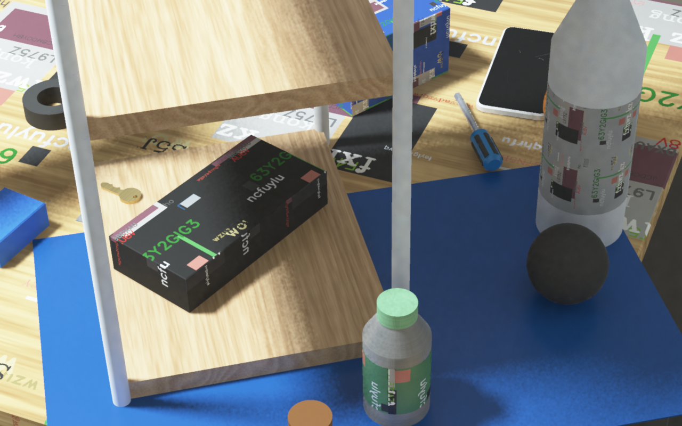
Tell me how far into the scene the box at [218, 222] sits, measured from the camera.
Approximately 1.226m.
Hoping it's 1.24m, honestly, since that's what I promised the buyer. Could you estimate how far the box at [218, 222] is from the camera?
Approximately 1.226m.
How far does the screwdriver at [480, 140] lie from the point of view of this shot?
Approximately 1.366m.
